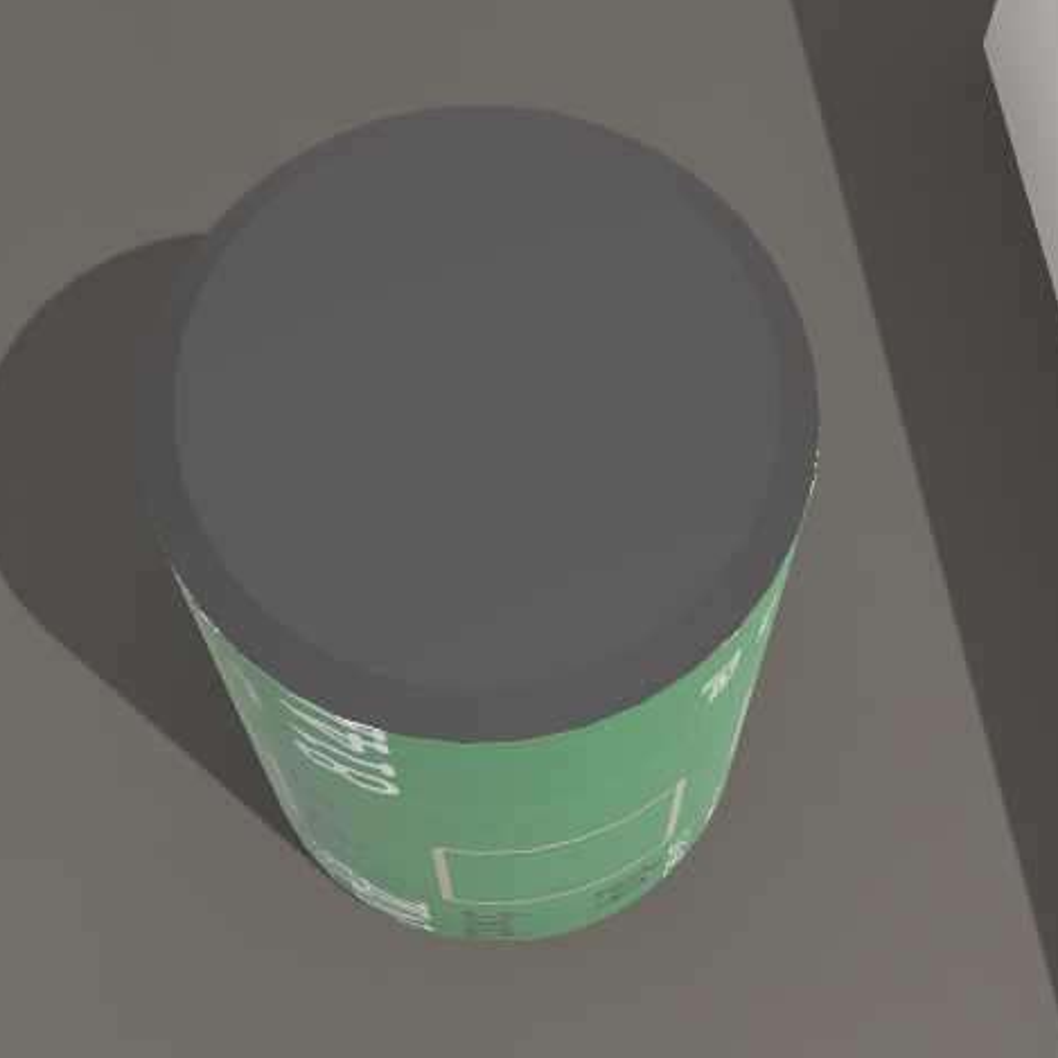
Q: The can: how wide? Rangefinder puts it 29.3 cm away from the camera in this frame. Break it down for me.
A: Depth = 29.3 cm, as given
Endpoints: (141, 417), (777, 606)
Apparent size = √((777 − 141)² + (606 − 417)²) = 663 px
Focal length ≈ 2550 px
Physical size = depth × apparent size / focal length = 29.3 × 663 / 2550 = 7.6 cm
